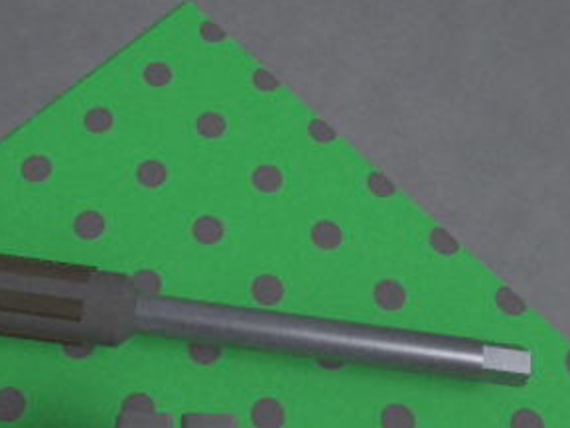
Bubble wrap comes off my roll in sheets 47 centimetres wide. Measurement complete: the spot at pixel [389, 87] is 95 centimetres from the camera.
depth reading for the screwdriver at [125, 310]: 11 centimetres
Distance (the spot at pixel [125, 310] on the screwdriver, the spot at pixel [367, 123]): 83 centimetres
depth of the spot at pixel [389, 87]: 95 centimetres
